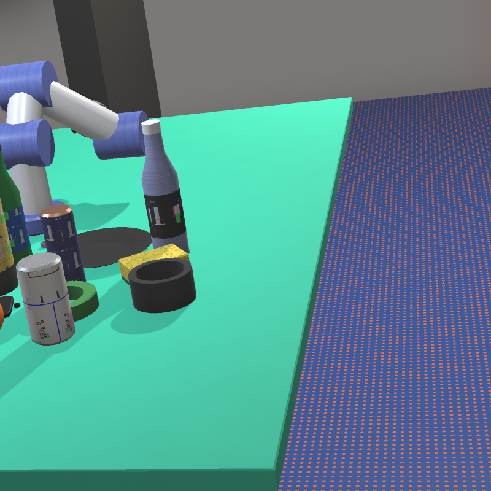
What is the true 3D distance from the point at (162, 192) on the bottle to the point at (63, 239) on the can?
That's roughly 0.18 m.
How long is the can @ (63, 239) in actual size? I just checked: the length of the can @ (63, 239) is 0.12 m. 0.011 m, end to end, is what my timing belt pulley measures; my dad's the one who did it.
The answer is 0.12 m.
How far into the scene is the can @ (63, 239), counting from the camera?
Depth: 1.63 m.
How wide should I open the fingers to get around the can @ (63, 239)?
0.05 m
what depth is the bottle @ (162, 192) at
1.67 m.
